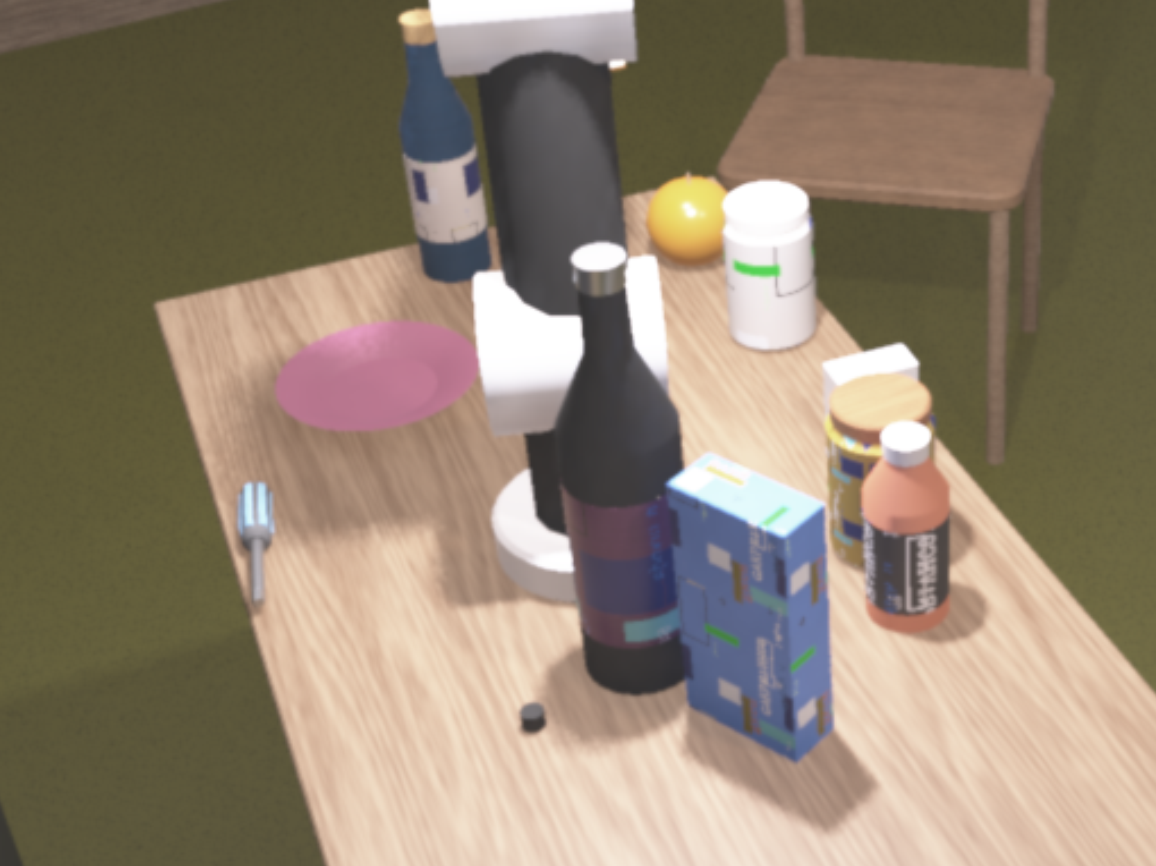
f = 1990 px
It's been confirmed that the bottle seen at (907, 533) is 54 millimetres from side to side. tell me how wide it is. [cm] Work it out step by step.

True size ≈ 5.4 cm (your figure)
No estimate is needed, so the answer is 5.4 cm.
